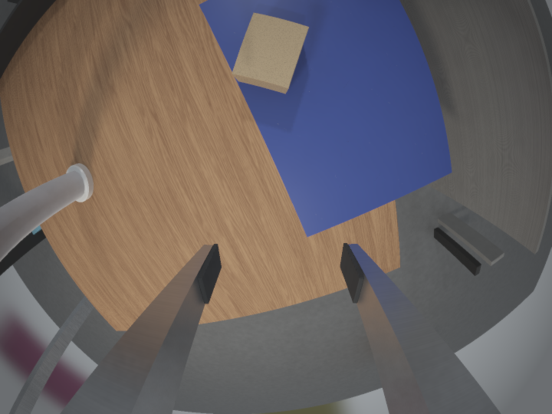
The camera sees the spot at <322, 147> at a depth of 38 cm.
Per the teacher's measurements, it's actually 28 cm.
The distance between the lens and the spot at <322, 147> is 28 cm.
